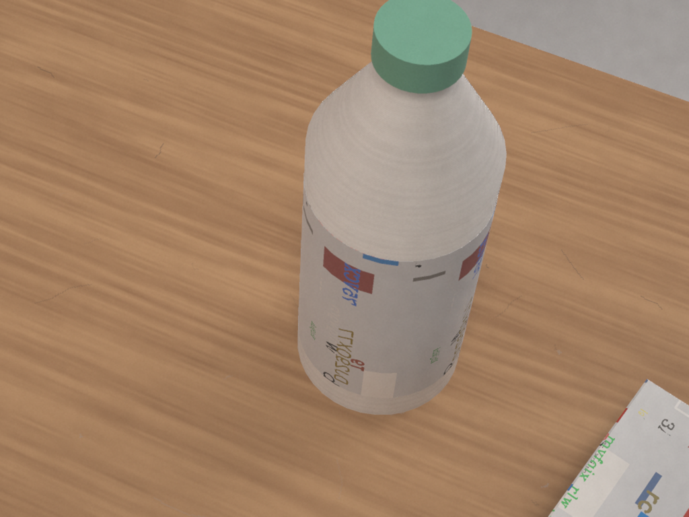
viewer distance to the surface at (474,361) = 55.9 cm
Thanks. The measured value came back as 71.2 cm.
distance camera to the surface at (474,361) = 71.2 cm
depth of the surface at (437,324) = 62.5 cm
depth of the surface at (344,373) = 66.4 cm
